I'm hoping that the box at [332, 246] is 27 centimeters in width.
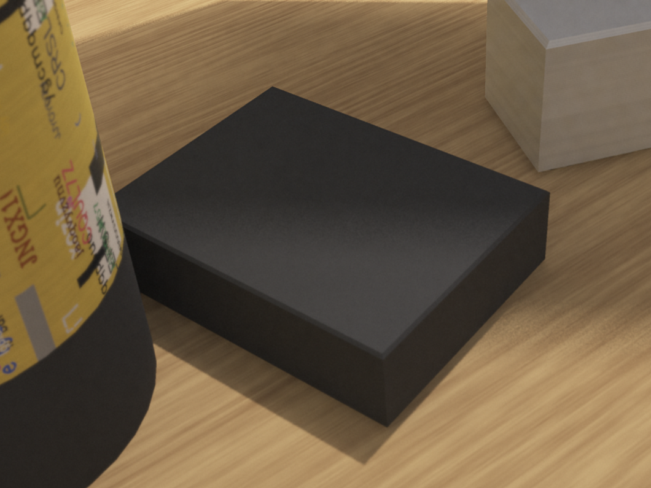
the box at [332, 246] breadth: 9.5 centimeters
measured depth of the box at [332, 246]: 25.2 centimeters
